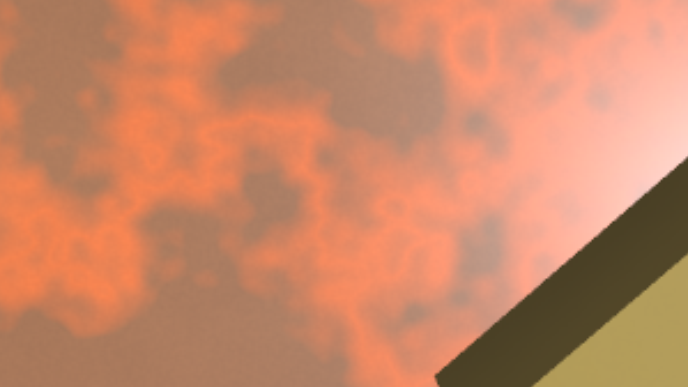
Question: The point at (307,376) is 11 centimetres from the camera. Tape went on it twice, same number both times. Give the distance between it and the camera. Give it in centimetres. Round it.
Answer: 11

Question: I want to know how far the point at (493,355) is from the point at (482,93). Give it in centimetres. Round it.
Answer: 3

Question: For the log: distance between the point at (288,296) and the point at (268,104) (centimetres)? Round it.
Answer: 2

